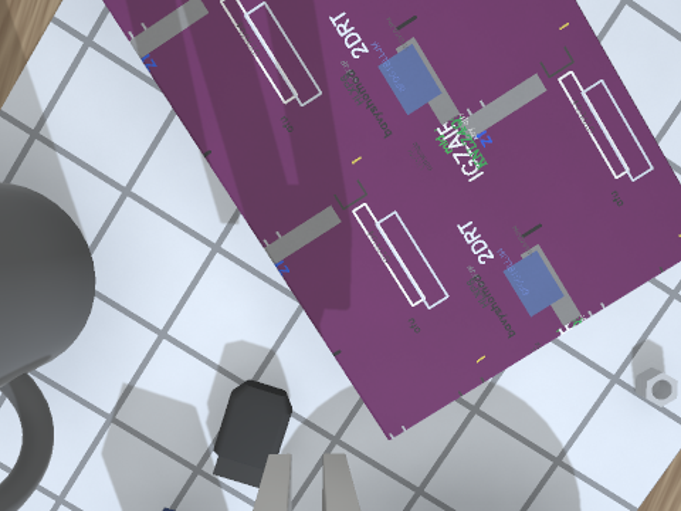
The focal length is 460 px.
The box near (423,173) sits 13.3 centimeters from the camera.
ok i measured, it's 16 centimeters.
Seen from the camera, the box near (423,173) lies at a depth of 16 centimeters.
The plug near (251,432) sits 22 centimeters from the camera.
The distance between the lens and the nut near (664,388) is 23.7 centimeters.
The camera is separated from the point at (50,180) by 22 centimeters.
